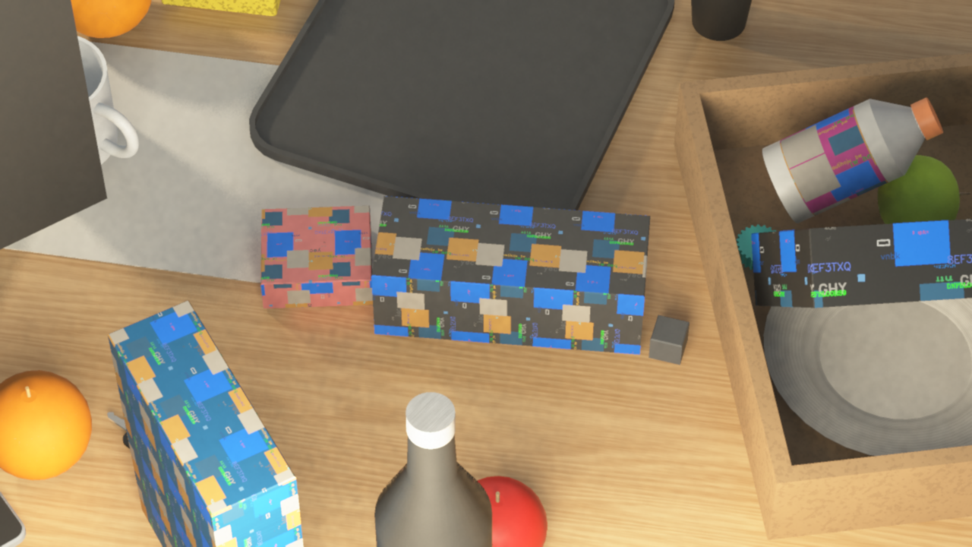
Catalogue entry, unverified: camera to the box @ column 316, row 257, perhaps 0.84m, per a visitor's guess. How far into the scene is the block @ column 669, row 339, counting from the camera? It's roughly 1.93m from the lens.
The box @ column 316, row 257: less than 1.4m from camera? No.
